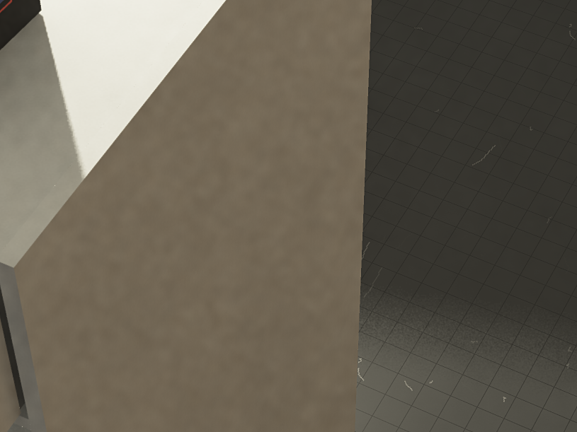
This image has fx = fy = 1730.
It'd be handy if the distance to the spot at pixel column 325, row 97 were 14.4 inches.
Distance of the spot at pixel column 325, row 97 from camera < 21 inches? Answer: no
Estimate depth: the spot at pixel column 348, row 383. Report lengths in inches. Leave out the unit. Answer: 37.4
